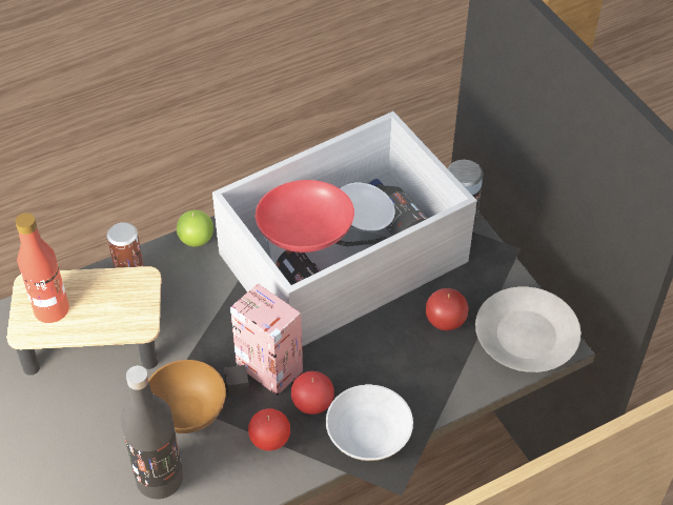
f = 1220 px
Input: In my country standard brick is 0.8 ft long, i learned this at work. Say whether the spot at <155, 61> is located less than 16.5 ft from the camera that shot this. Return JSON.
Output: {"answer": true}
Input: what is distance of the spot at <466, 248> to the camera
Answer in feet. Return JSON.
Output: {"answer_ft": 7.3}
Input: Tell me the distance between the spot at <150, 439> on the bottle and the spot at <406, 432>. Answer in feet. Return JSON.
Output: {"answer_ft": 1.4}
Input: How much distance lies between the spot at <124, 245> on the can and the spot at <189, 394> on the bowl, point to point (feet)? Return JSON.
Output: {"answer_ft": 0.9}
